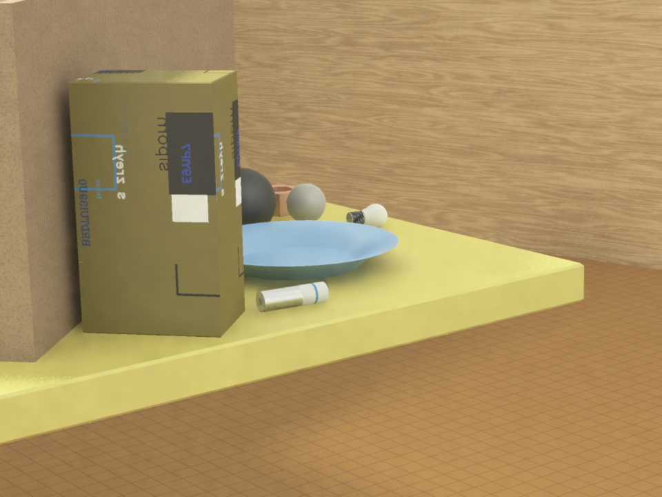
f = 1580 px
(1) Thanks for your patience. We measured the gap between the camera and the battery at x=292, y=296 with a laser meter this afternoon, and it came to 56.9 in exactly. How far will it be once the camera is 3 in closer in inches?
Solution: 53.9 in
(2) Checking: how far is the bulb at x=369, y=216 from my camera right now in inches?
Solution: 69.5 in
